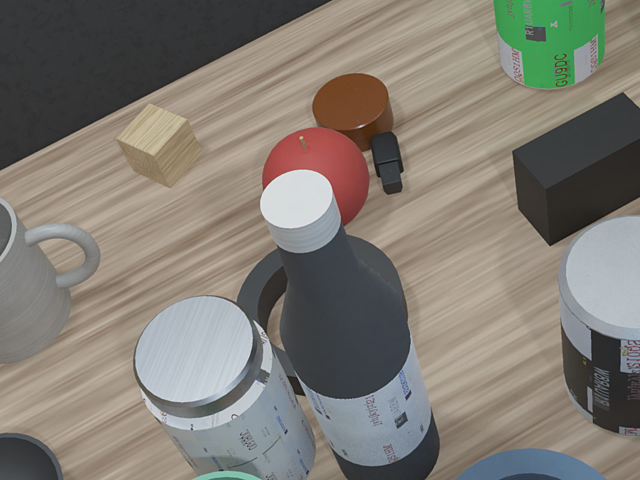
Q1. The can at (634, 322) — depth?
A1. 50.1 cm

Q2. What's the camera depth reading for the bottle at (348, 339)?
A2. 47.4 cm

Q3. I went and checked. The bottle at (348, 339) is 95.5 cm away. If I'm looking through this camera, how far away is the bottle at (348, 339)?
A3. 95.5 cm

